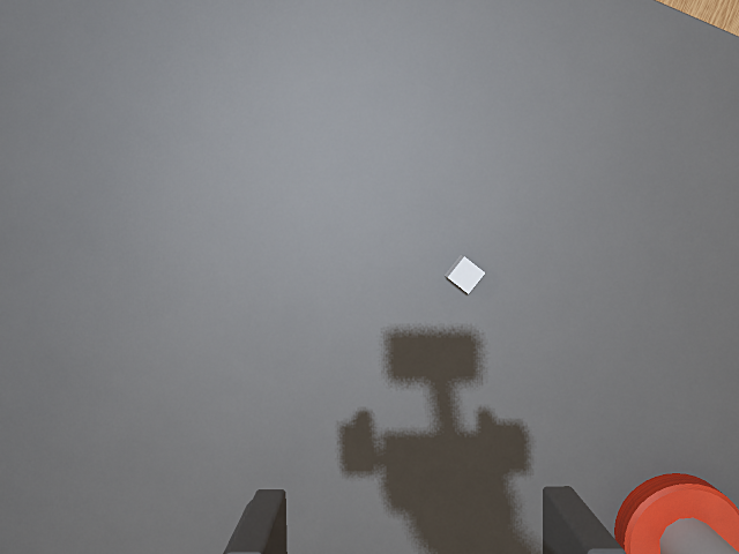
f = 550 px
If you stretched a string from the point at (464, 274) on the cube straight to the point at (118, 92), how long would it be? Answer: 279 mm
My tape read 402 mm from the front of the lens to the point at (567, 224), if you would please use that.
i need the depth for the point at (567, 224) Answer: 402 mm
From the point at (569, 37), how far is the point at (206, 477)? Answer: 420 mm
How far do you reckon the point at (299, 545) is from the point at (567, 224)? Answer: 317 mm
